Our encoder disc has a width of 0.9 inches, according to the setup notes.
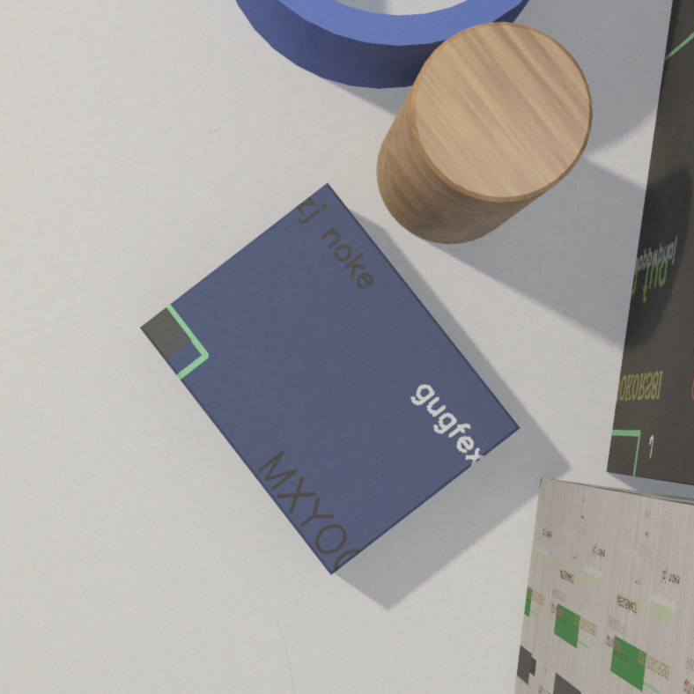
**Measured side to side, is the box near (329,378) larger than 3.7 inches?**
No

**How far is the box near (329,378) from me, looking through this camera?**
Estimated at 15.4 inches.

